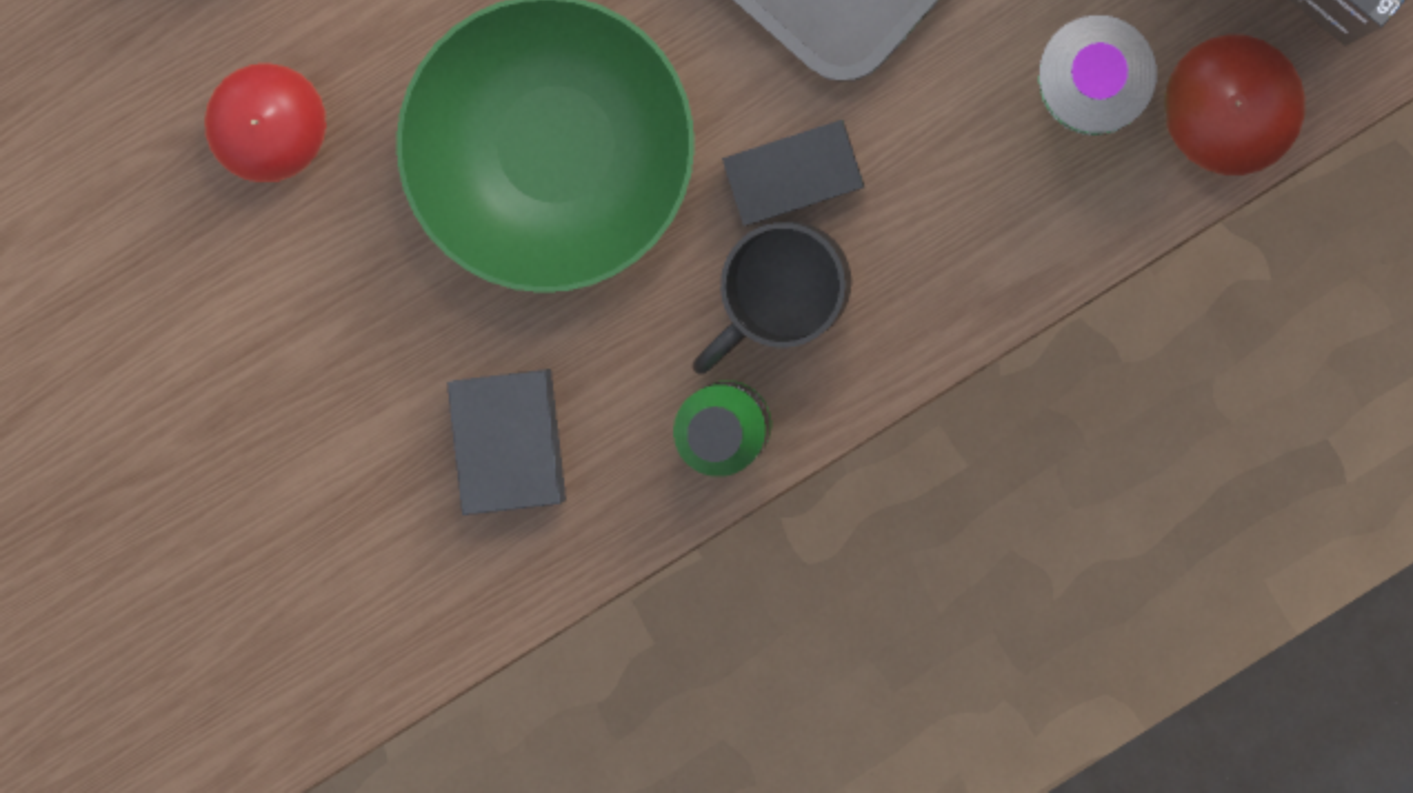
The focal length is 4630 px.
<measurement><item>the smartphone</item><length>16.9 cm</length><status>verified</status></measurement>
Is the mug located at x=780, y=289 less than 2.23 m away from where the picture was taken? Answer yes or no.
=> no
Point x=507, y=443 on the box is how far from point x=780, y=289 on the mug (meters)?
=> 0.18 m
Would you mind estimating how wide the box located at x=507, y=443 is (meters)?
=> 0.06 m
